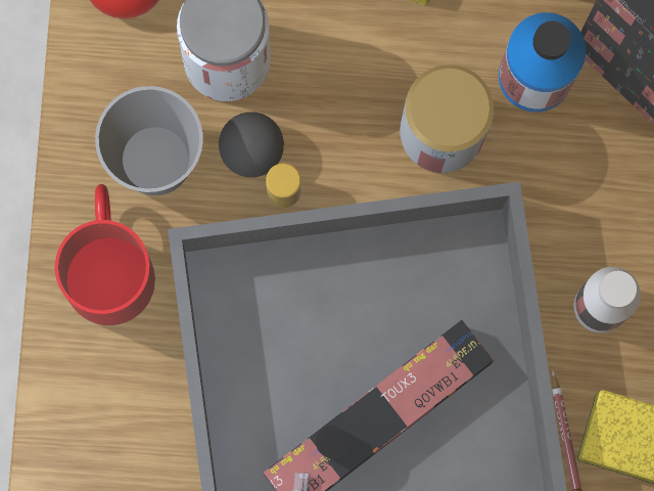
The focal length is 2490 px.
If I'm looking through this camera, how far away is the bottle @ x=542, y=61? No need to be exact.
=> 2.1 metres
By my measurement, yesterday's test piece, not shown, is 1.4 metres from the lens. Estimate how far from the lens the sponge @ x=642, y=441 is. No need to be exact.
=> 2.1 metres
